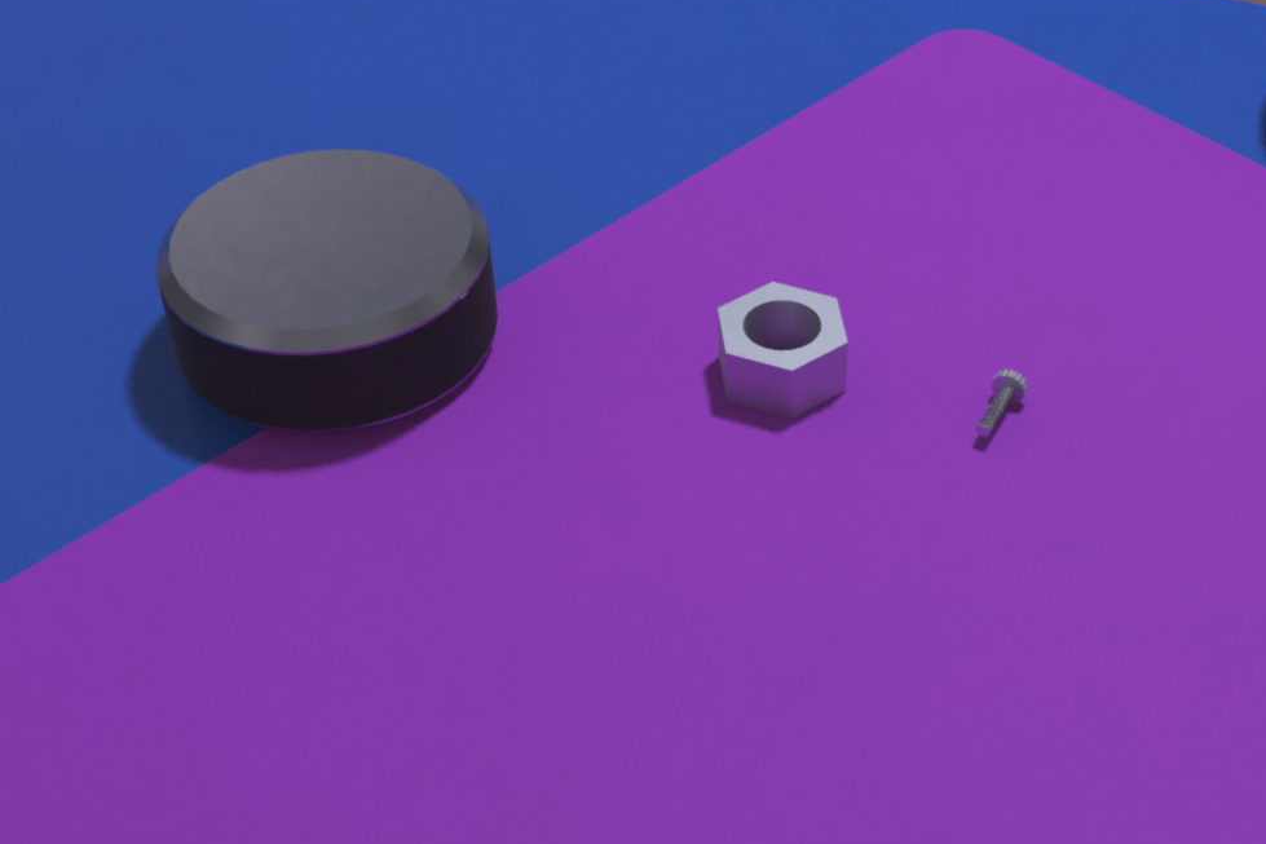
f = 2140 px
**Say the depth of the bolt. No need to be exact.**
Somewhere near 22 inches.

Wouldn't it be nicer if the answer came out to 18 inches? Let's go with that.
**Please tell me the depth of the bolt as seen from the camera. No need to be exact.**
Somewhere near 22 inches.

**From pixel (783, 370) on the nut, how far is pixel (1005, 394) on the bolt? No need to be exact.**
About 2 inches, straight-line.

